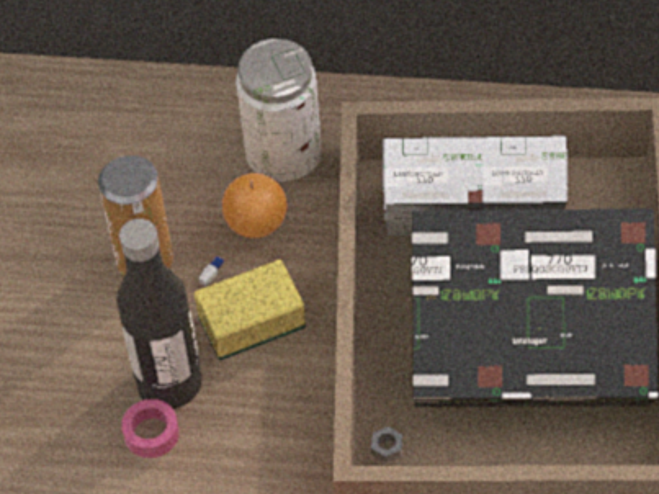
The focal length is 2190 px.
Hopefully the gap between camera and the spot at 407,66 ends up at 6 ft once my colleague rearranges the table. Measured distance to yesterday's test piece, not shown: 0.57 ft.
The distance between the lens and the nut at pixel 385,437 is 6 ft.
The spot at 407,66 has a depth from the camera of 7 ft.
